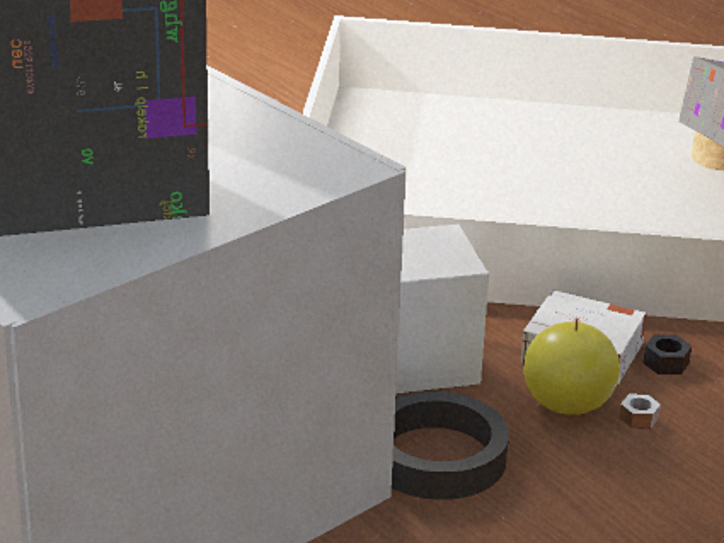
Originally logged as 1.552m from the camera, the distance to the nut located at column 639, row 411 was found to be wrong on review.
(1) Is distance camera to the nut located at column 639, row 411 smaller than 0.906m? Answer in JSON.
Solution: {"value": false}
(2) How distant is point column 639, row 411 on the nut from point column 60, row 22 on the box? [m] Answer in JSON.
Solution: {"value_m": 0.559}
